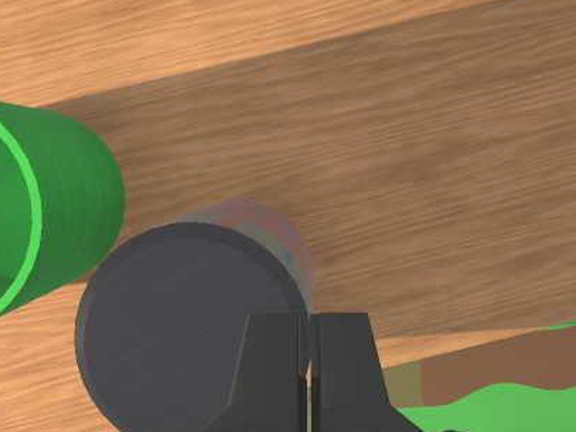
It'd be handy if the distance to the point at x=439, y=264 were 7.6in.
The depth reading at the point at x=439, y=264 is 12.4in.
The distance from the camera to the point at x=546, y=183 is 12.2in.
